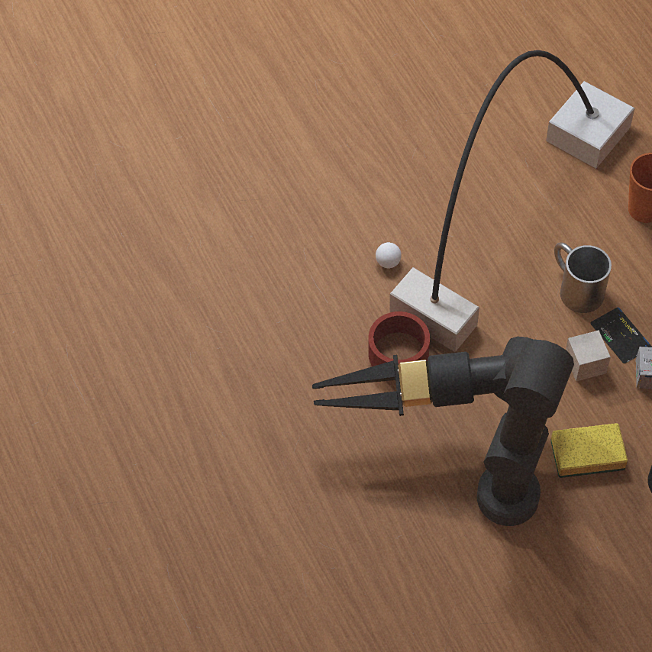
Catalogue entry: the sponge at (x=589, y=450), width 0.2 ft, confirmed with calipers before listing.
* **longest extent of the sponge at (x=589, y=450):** 0.3 ft
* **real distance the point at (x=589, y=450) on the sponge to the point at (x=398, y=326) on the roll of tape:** 1 ft
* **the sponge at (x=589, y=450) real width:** 0.2 ft
